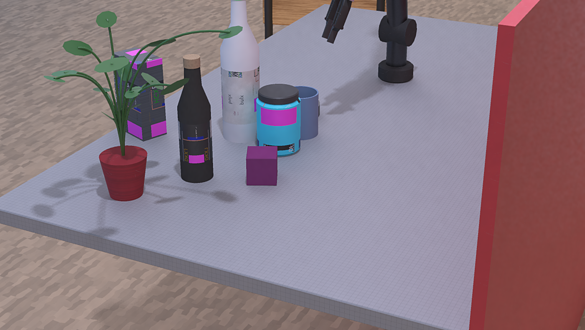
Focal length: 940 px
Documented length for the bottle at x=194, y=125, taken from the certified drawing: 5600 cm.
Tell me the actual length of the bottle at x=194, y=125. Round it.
It looks closer to 24 cm, so I'd double-check that 5600 cm.
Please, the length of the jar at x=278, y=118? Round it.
14 cm.
